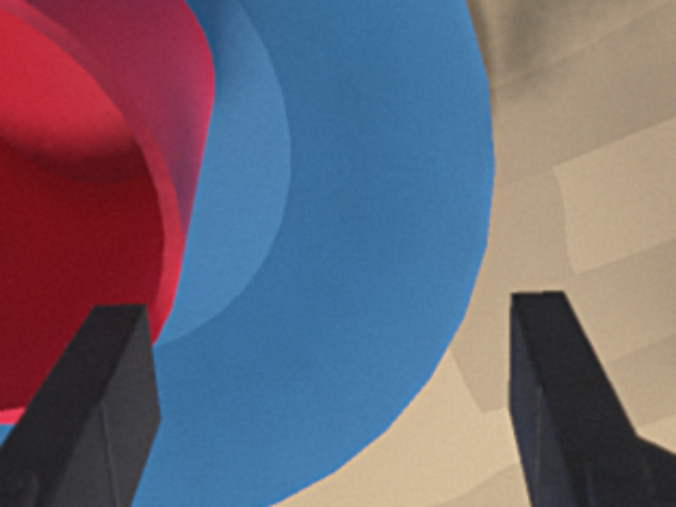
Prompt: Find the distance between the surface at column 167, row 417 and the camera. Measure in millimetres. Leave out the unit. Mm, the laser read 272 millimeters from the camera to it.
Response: 272

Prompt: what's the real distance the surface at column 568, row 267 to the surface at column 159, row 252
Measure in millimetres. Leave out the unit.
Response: 107

